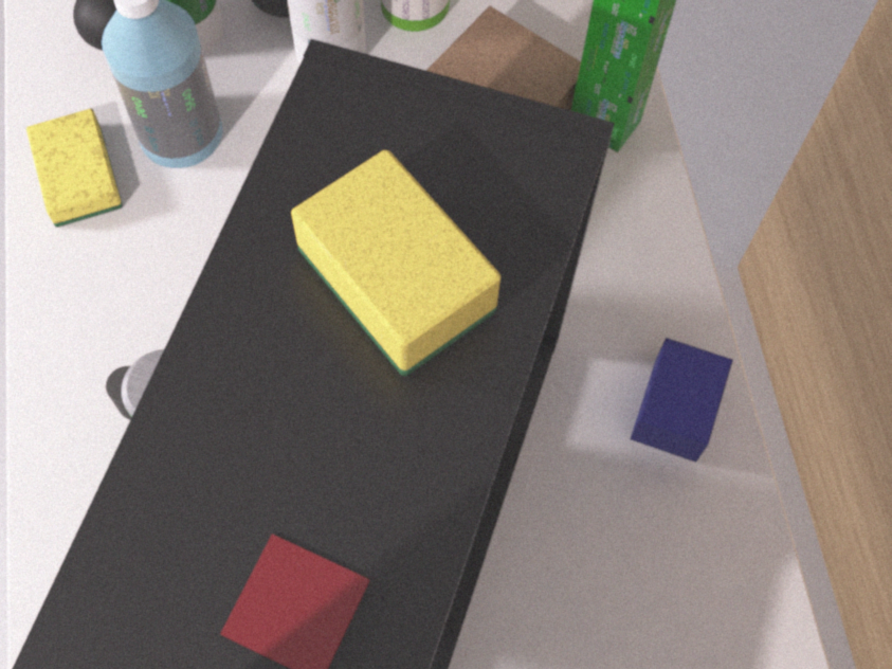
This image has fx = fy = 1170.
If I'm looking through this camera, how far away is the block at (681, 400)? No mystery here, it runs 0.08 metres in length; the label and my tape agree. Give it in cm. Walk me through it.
True size = 8.0 cm (given)
Edges: (665, 451), (699, 348)
Apparent size = sqrt((699 - 665)^2 + (451 - 348)^2) = 108 px
Distance from the camera = focal length * true size / apparent size = 1170 * 8.0 / 108 = 86.7 cm
